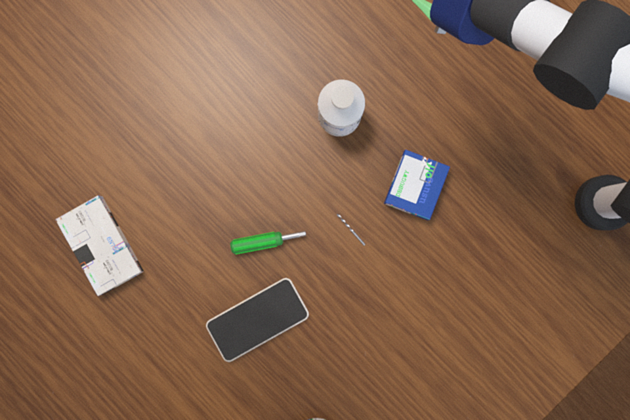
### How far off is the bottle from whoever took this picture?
1016 millimetres

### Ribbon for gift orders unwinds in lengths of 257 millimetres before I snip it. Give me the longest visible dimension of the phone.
145 millimetres

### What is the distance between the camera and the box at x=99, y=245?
1129 millimetres

